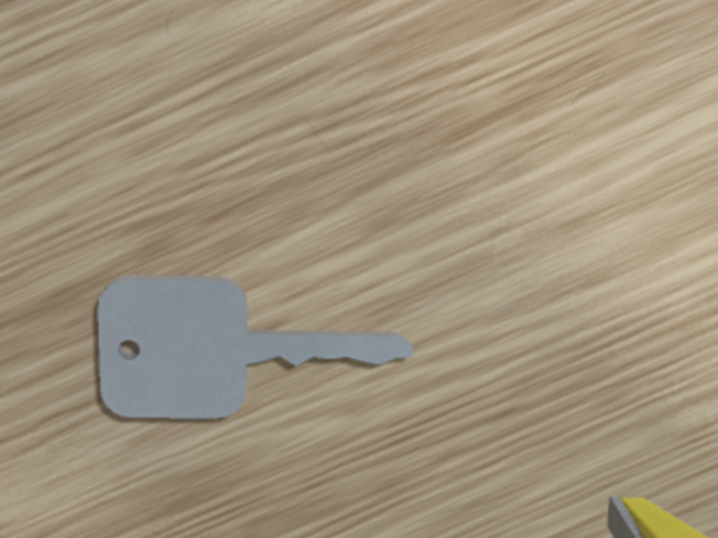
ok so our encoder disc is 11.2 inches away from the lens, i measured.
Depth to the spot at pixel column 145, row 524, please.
7.8 inches
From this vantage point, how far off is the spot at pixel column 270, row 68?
6.9 inches
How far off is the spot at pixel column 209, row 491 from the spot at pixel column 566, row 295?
3.1 inches
